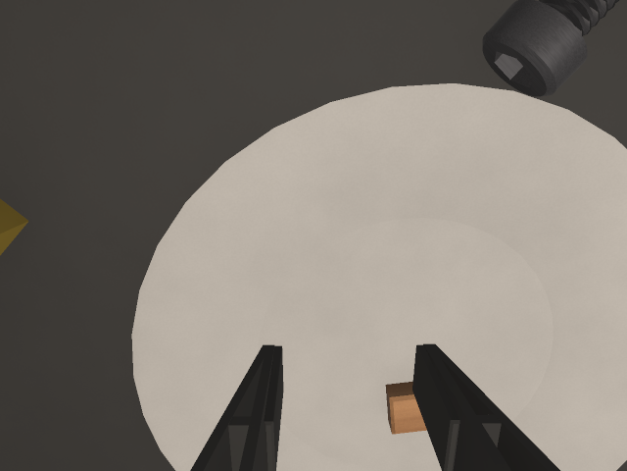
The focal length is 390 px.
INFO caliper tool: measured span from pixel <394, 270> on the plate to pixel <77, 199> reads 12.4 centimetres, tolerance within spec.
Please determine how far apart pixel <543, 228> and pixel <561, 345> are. Straight line: 5.8 centimetres.
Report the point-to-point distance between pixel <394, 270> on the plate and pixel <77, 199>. Straight line: 12.4 centimetres.
